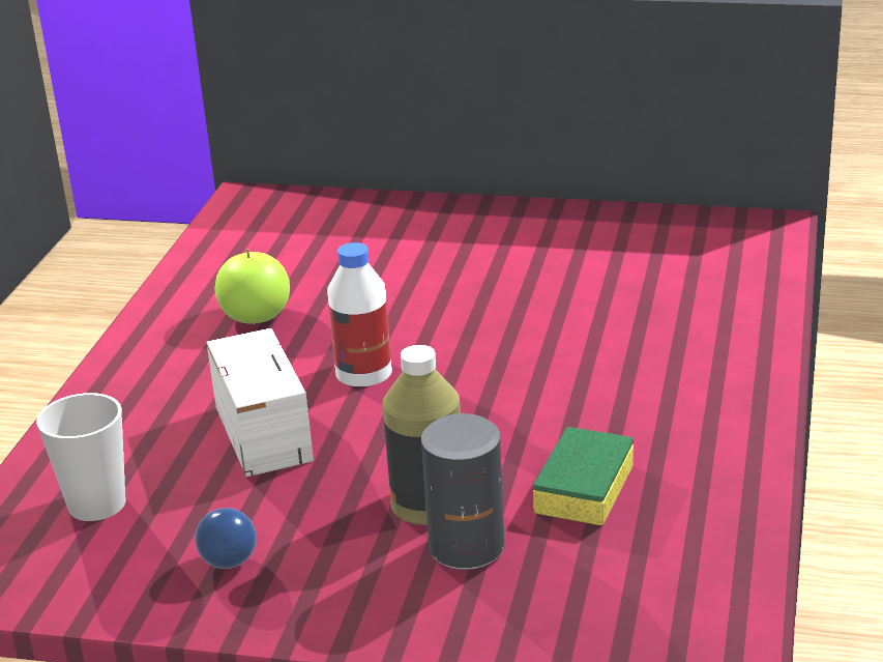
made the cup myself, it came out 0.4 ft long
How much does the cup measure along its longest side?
0.4 ft

